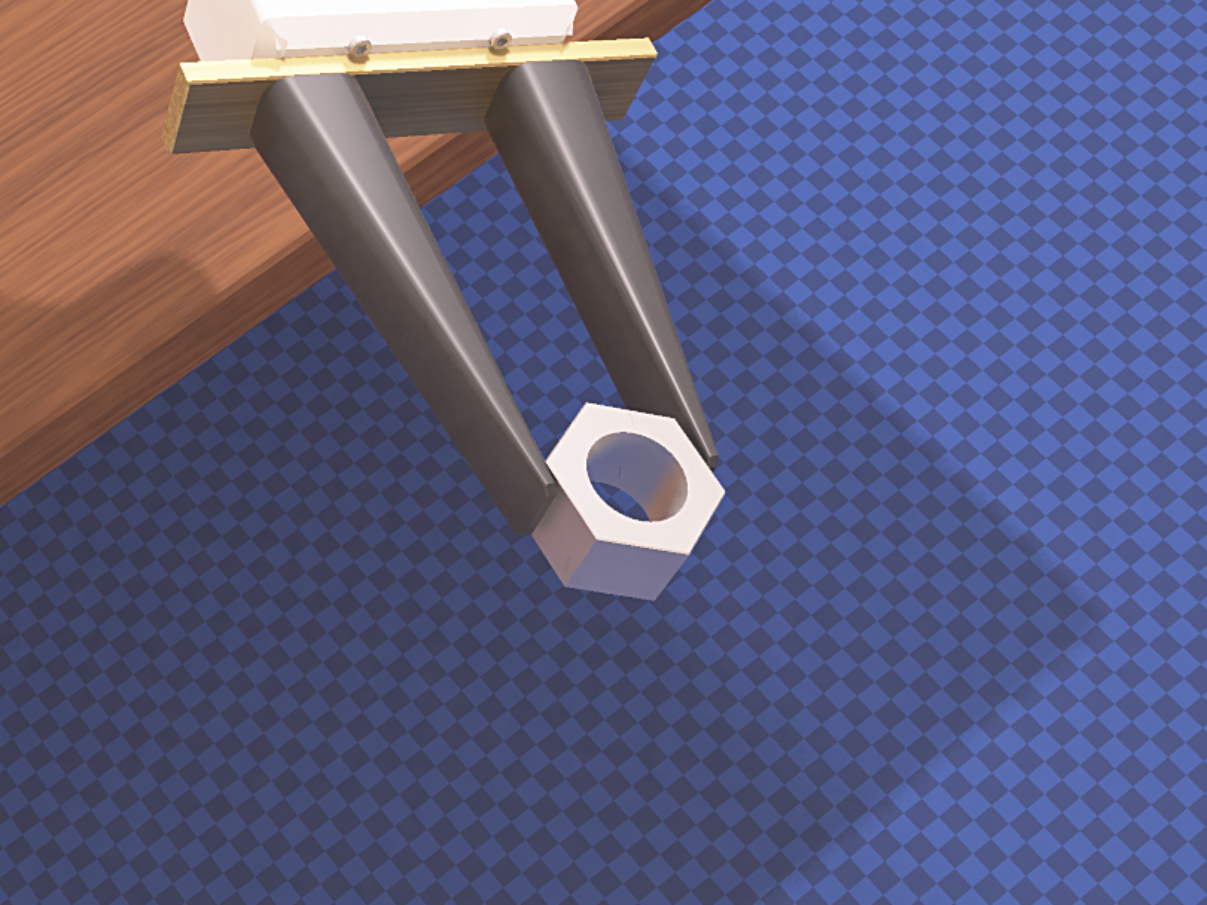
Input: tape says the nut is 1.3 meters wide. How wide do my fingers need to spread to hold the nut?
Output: Roughly 0.031 meters. The 1.3 meters figure must have the wrong number or unit.
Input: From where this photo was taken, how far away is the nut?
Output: 0.368 meters.
